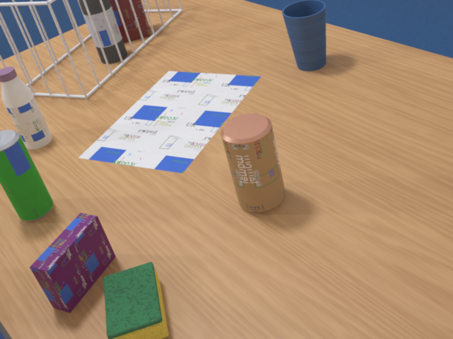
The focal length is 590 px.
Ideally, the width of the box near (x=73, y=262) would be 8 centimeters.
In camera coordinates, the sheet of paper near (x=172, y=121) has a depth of 103 centimeters.
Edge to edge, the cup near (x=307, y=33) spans 7 centimeters.
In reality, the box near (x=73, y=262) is 10 centimeters wide.
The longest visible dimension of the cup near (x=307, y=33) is 13 centimeters.
